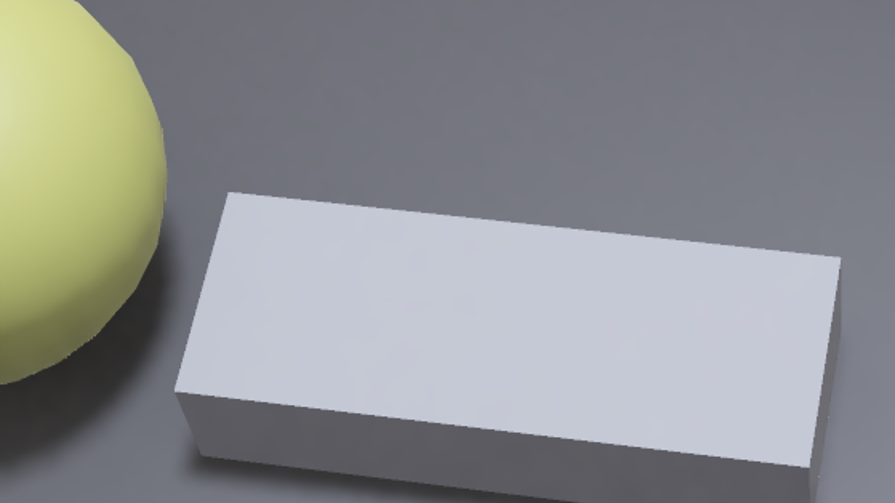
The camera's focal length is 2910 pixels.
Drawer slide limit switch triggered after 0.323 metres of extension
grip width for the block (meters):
0.046
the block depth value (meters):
0.489
